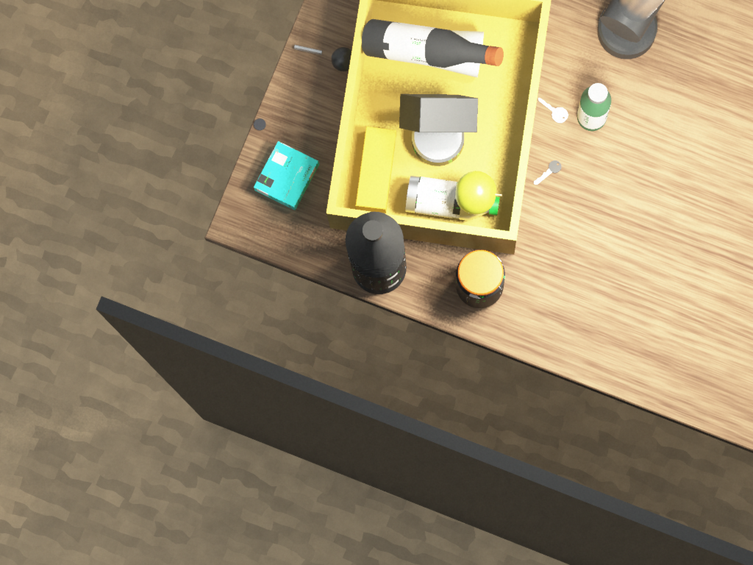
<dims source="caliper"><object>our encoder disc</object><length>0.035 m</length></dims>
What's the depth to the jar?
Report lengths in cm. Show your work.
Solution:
True span ≈ 7.4 cm
Edge pixels: (456, 279), (504, 279)
Apparent span = 504 − 456 = 48 px
Focal length ≈ 2260 px
Distance = focal length × true span ÷ apparent span = 2260 × 7.4 ÷ 48 = 348.4 cm
